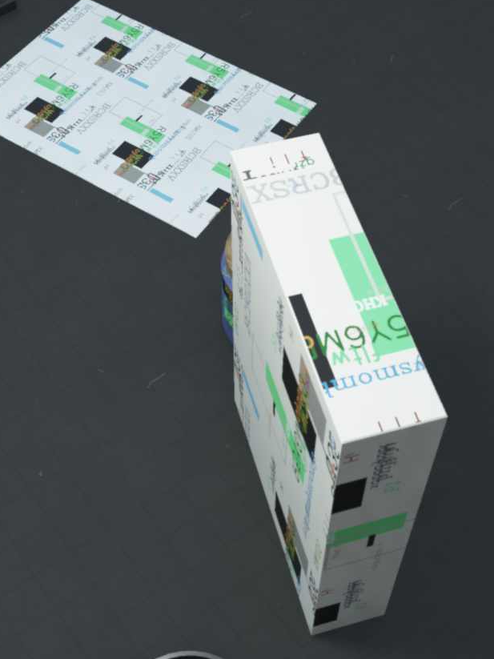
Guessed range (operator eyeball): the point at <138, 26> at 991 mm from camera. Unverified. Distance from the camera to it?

Roughly 1110 mm from the viewpoint.

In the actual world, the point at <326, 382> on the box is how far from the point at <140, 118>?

It comes to 582 mm.

